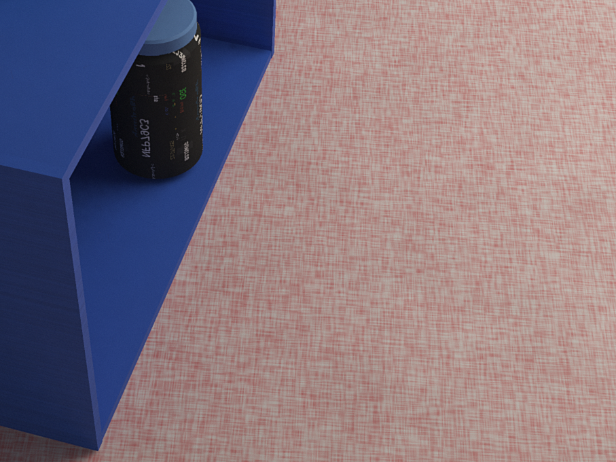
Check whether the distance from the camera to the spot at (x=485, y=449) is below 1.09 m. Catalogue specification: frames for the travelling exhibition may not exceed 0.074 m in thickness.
Yep.
